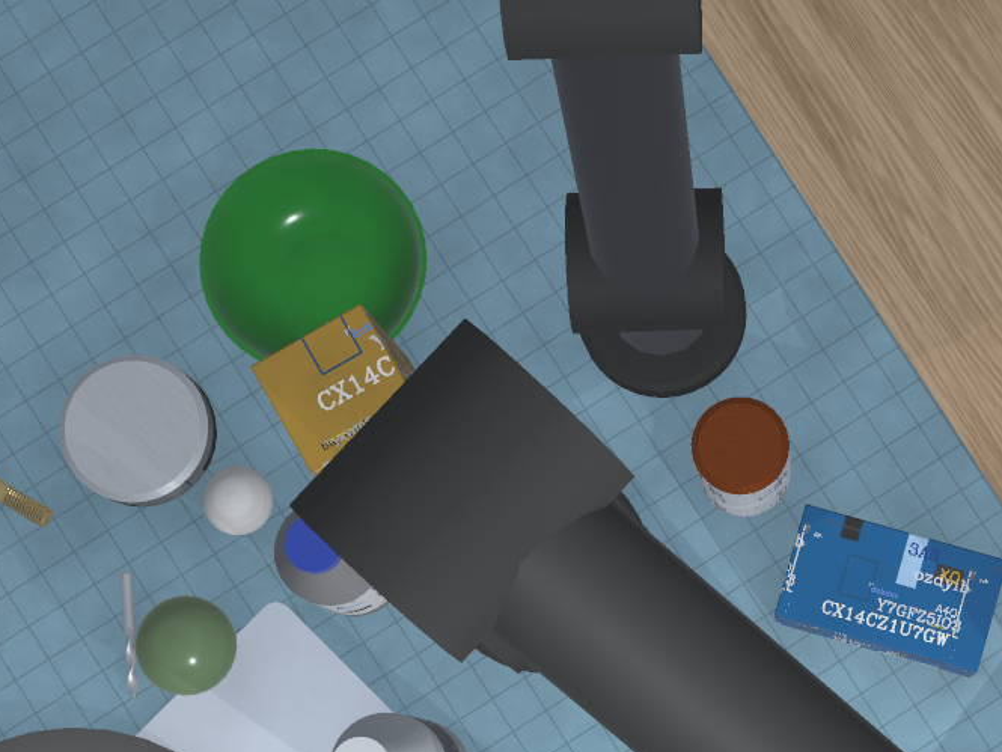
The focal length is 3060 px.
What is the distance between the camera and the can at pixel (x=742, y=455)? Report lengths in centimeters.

164 cm

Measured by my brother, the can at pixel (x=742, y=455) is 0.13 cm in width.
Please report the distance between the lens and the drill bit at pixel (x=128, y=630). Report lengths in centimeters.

176 cm

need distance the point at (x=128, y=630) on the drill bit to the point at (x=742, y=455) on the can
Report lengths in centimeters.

39 cm

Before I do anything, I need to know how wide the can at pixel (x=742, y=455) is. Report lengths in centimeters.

Roughly 5 cm. The 0.13 cm figure must have the wrong number or unit.

